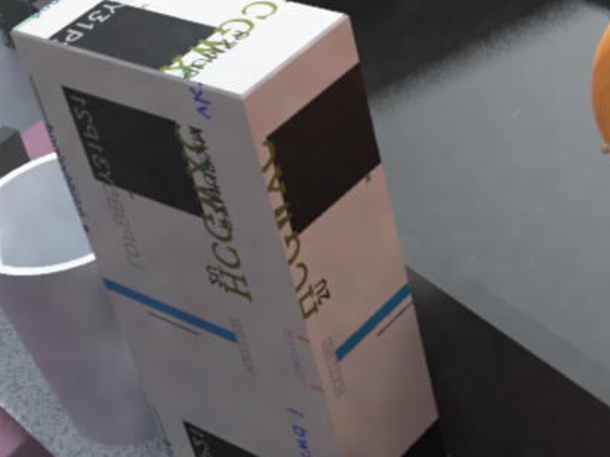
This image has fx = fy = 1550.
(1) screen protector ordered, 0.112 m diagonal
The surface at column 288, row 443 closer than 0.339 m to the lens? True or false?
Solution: False
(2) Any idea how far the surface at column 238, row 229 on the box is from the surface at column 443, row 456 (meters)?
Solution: 0.113
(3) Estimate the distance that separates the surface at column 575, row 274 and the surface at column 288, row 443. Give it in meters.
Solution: 0.14
